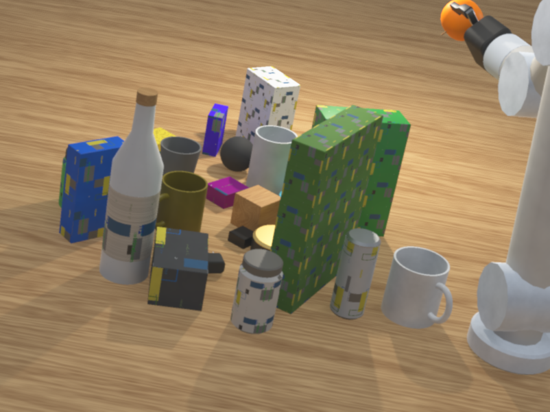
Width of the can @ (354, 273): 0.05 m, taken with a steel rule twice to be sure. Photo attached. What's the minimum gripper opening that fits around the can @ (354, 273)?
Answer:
0.05 m
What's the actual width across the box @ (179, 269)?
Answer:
About 0.08 m
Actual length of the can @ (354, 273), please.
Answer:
About 0.14 m
